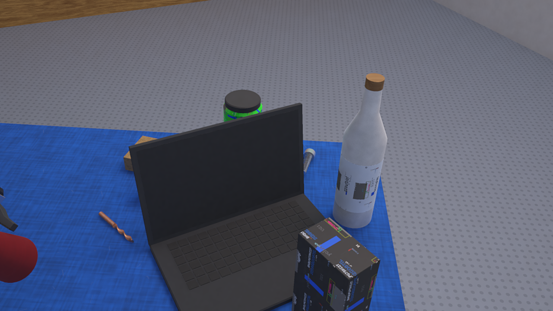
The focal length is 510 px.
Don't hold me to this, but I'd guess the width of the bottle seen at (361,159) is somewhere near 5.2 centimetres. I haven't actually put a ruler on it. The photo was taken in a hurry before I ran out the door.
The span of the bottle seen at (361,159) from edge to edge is 7.3 centimetres.
